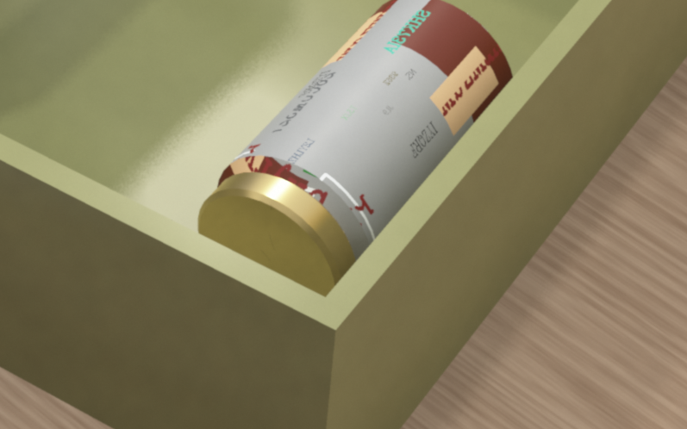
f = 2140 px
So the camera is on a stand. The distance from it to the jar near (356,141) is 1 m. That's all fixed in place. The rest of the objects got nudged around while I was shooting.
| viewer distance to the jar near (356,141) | 1 m |
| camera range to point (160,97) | 1.136 m |
